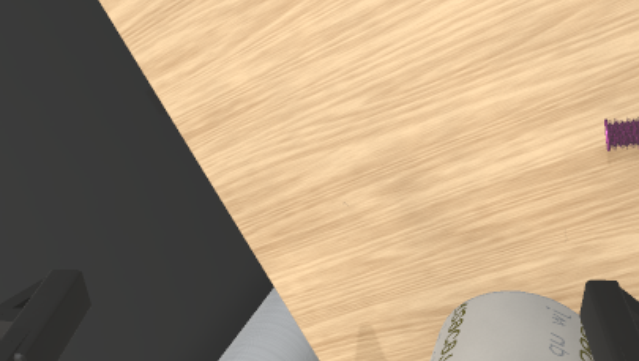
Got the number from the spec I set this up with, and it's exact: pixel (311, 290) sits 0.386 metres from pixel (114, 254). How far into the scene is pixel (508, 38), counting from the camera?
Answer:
0.225 metres
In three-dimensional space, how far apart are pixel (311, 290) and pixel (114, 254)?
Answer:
0.386 metres
